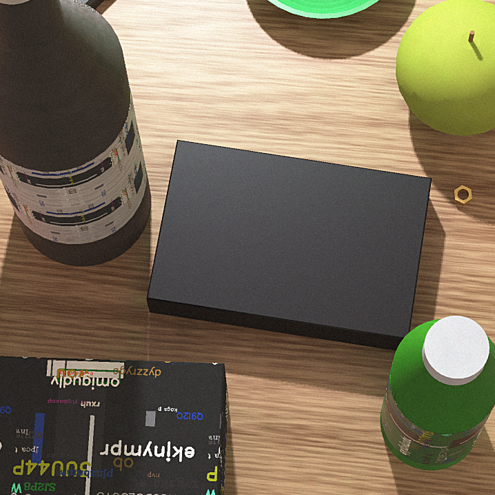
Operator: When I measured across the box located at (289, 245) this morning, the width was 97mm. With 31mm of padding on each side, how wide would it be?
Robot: 159mm
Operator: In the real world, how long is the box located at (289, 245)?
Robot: 142mm
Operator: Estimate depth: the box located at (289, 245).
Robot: 974mm
